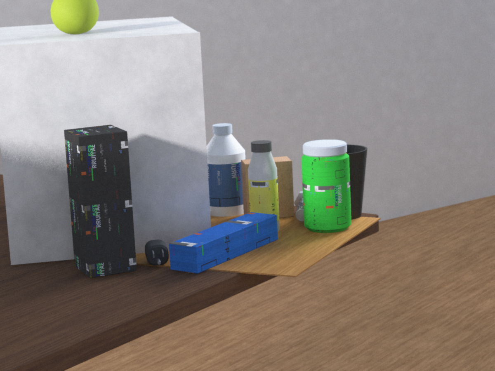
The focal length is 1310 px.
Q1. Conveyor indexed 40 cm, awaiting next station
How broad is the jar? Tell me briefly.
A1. The span of the jar from edge to edge is 7 cm.

